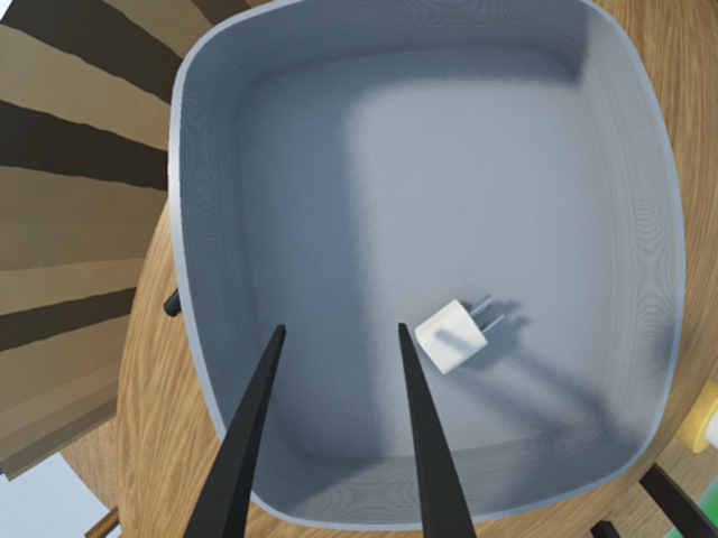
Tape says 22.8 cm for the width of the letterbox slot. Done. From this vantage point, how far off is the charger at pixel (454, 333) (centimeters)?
Around 14.3 cm.
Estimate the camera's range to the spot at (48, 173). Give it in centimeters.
23.7 cm or so.
